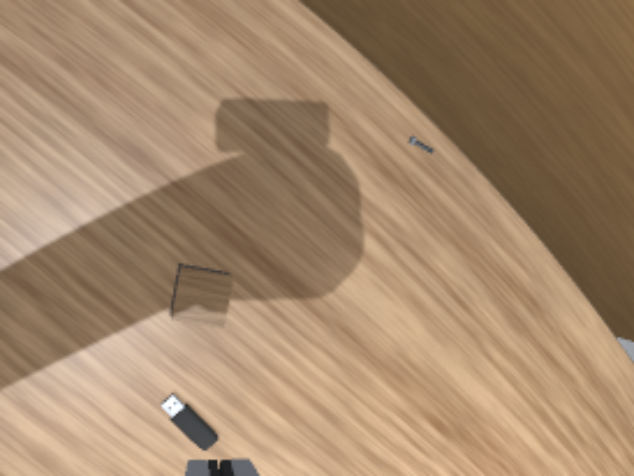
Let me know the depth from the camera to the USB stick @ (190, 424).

It's roughly 0.38 m from the lens.

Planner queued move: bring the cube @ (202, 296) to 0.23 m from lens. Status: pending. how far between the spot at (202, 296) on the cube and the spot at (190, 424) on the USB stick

My estimate is 0.09 m.

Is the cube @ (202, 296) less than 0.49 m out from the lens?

Yes.

